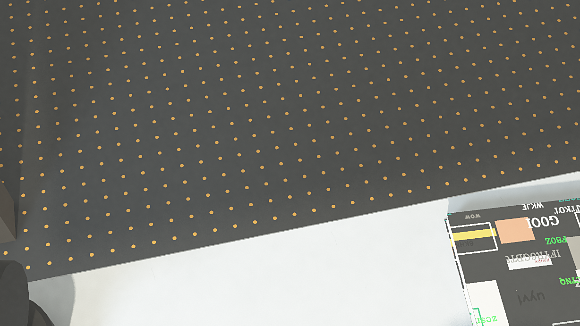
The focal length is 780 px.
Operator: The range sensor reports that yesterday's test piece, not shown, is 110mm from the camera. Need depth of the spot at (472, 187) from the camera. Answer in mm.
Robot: 1749mm
